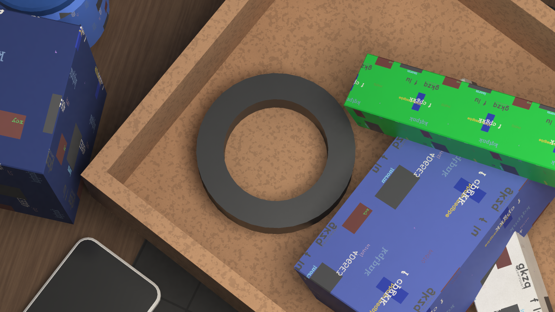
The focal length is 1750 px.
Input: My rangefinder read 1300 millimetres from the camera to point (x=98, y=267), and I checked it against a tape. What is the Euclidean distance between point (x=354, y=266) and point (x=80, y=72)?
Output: 236 millimetres
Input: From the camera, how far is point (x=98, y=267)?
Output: 1300 millimetres
